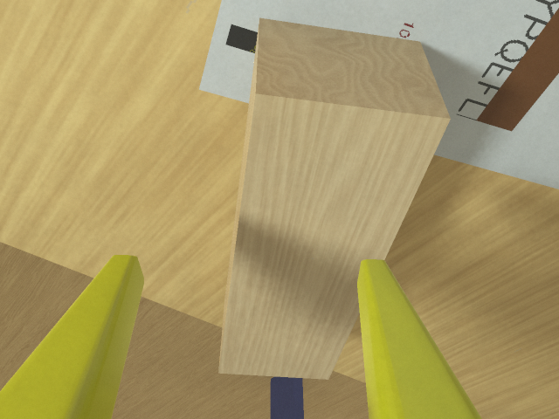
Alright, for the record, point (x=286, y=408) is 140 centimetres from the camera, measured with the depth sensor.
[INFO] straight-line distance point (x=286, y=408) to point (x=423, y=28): 141 centimetres
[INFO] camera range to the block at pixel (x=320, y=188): 11 centimetres
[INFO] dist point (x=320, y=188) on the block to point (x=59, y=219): 9 centimetres
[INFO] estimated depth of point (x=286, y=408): 140 centimetres
